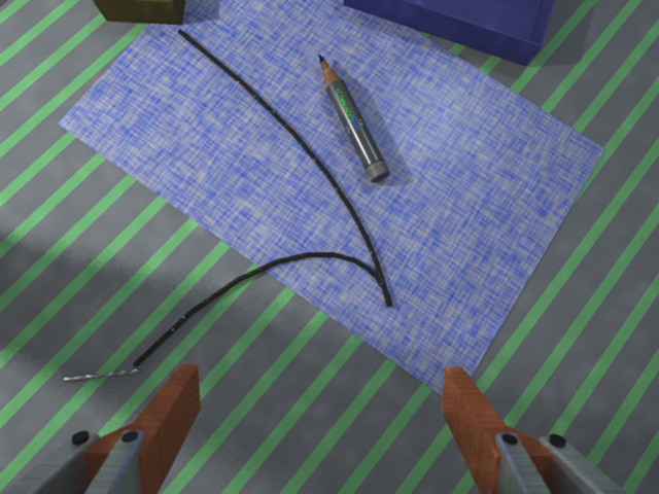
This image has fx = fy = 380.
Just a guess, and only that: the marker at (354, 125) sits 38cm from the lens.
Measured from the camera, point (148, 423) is 12.6cm away.
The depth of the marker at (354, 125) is 28.6cm.
